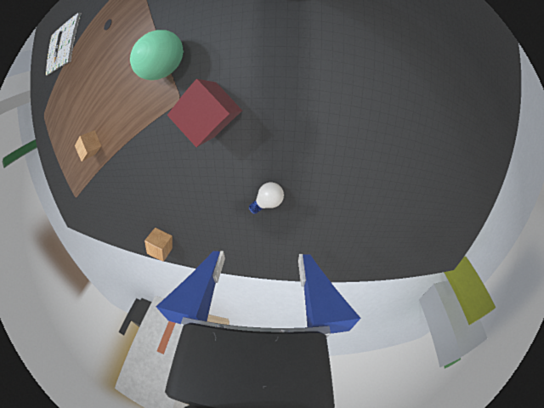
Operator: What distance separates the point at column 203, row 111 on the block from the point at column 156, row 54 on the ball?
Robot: 9.7 cm.
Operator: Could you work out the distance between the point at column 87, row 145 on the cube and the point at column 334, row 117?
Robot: 44.9 cm.
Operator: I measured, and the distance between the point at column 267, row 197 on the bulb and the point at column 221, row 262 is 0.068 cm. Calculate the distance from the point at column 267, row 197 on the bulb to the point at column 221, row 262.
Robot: I think there's been a mix-up: it looks like 12.6 cm, not 0.068 cm.
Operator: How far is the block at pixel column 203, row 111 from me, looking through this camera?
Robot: 17.1 cm.
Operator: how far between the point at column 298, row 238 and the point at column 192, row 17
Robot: 40.3 cm.
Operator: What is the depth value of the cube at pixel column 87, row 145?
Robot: 22 cm.
